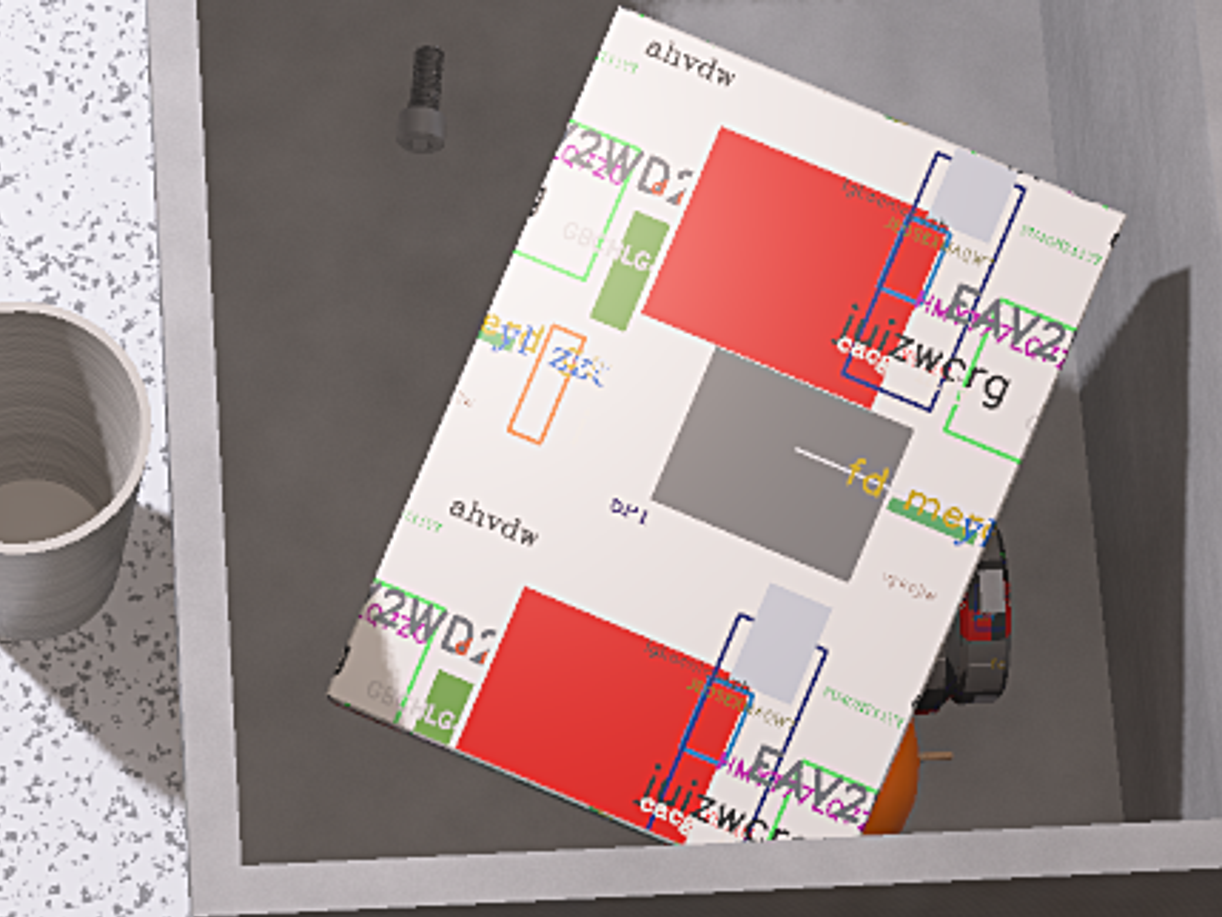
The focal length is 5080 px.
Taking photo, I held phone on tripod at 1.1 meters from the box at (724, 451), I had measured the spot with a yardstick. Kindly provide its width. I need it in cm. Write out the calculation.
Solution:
Depth ≈ 110.0 cm (your figure)
Edge pixels: (475, 350), (975, 564)
Apparent size = √((975 − 475)² + (564 − 350)²) = 544 px
Physical size = depth × apparent size ÷ focal length = 110.0 × 544 ÷ 5080 = 11.8 cm
